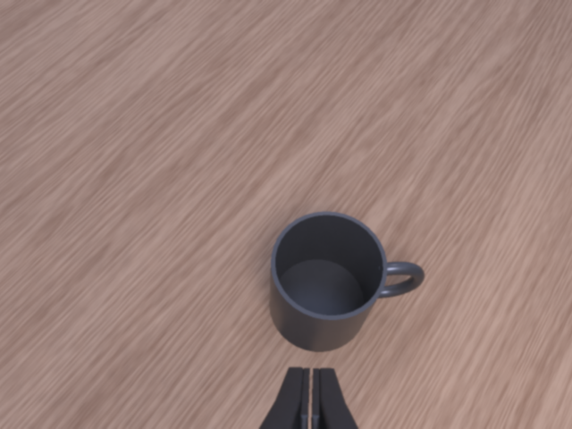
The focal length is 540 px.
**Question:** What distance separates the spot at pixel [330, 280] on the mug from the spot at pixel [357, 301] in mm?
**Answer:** 29 millimetres.

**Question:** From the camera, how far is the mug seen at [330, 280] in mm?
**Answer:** 458 millimetres.

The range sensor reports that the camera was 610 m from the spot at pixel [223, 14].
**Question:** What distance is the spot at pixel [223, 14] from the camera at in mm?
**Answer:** I think there's been a mix-up: it looks like 606 millimetres, not 610 m.

